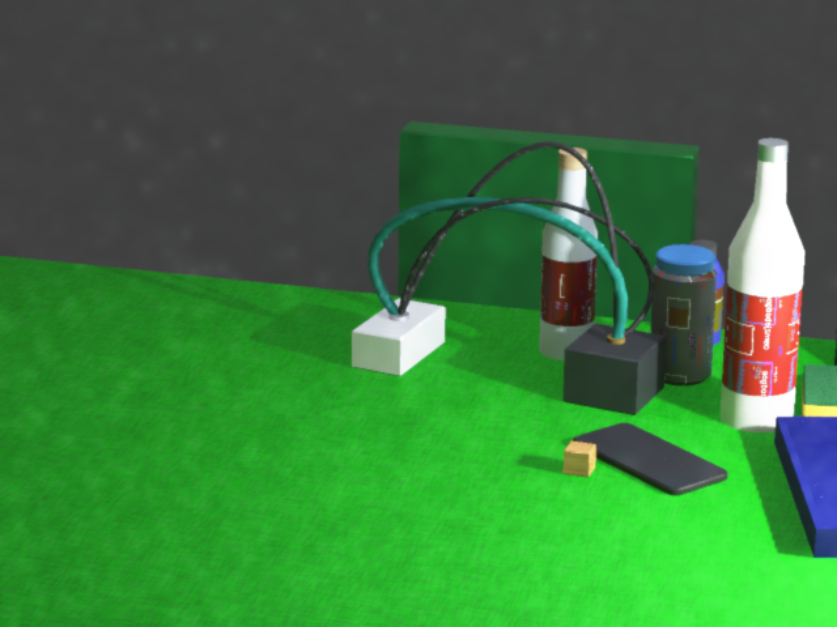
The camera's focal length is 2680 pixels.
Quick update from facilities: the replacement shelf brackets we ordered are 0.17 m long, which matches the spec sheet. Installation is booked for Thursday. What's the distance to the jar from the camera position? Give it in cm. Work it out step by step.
Actual span ~ 15.0 cm
Opposite edges: (679, 385), (686, 245)
Span in the image = sqrt((686 - 679)**2 + (385 - 245)**2) = 140 px
Depth = focal length * actual span / span in the image = 2680 * 15.0 / 140 = 287.1 cm
